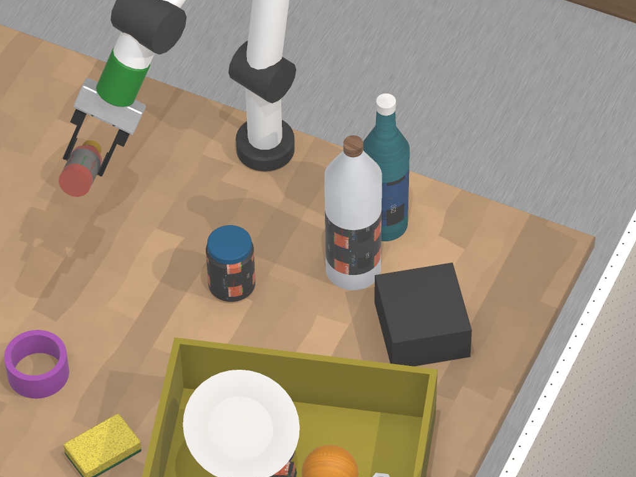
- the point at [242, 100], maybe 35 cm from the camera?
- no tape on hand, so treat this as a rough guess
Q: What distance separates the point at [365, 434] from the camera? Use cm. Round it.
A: ~410 cm
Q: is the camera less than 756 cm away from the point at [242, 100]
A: yes
